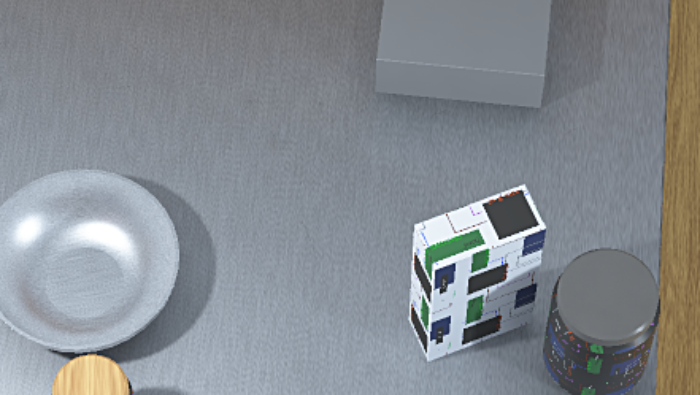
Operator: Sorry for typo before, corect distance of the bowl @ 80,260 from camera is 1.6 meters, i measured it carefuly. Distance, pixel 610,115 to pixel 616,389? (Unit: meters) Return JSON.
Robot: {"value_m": 0.2}
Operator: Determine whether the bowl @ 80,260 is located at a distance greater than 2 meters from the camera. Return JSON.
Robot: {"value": false}
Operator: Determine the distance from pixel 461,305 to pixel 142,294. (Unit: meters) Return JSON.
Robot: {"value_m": 0.2}
